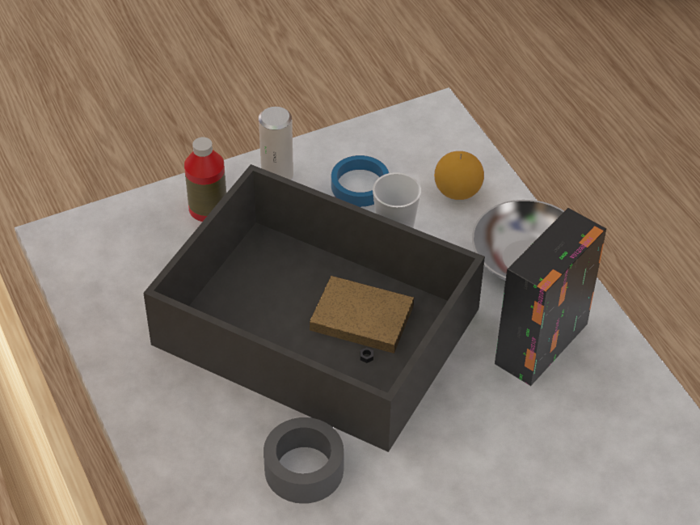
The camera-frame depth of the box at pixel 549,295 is 6.6 feet.
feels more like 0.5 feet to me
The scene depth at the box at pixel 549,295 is 6.6 feet.
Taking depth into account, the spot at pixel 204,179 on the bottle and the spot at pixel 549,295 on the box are 2 feet apart.
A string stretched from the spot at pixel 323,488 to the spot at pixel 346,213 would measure 1.5 feet.
